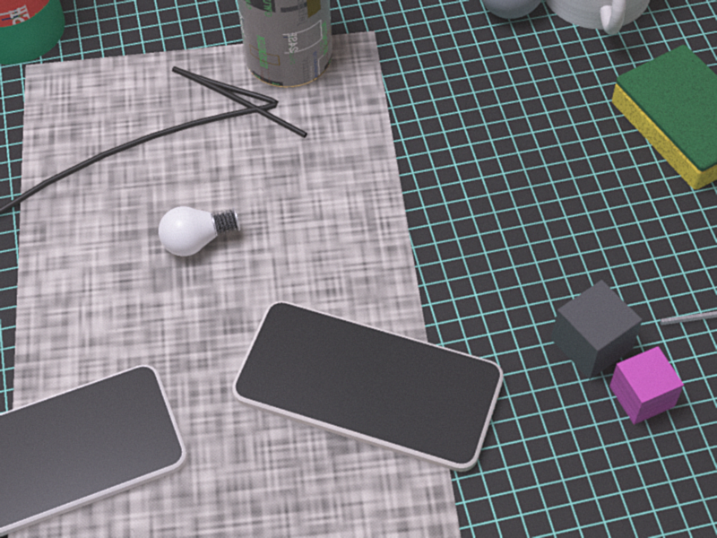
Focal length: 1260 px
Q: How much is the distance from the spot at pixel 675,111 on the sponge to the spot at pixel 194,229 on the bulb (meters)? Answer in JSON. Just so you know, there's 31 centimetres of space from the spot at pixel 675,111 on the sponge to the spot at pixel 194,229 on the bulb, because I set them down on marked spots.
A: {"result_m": 0.31}
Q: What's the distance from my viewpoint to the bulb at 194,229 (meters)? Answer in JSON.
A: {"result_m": 0.745}
